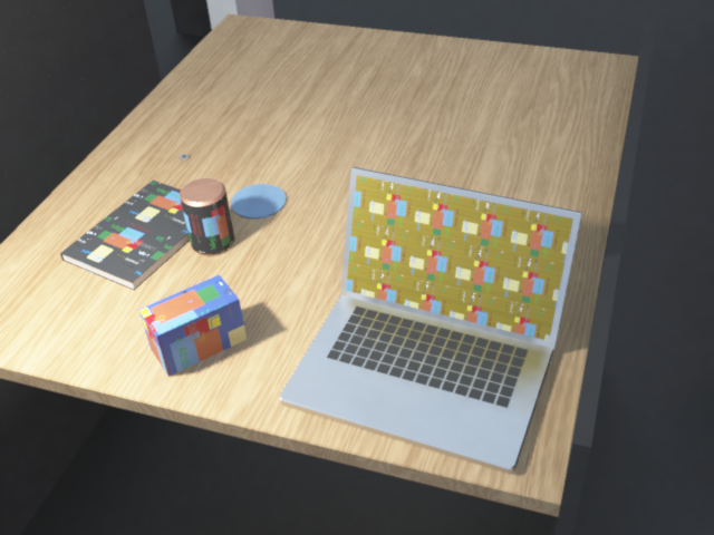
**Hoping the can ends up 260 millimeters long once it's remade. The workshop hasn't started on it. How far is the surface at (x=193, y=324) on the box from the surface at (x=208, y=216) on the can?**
Approximately 234 millimeters.

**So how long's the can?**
Approximately 126 millimeters.

